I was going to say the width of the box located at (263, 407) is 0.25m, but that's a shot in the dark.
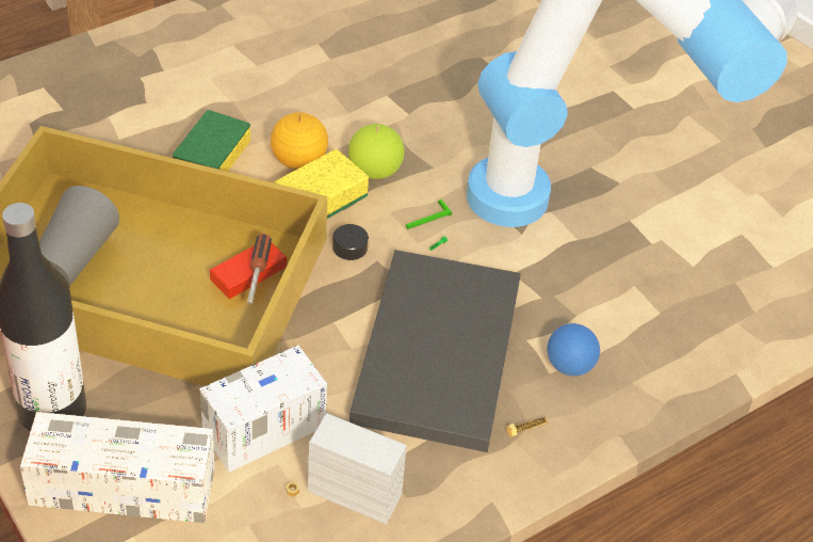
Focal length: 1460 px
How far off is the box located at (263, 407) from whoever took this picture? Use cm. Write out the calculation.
Physical size ≈ 12.6 cm
Opposite edges: (213, 430), (323, 379)
Apparent size = √((323 − 213)² + (430 − 379)²) = 121 px
Depth = focal length × physical size / apparent size = 1460 × 12.6 / 121 = 152.0 cm
